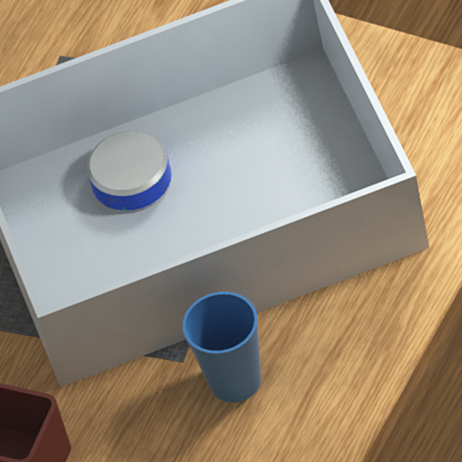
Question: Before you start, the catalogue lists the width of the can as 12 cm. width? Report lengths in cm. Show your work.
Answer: True span ≈ 12.0 cm (given)
No estimate is needed, so the answer is 12.0 cm.
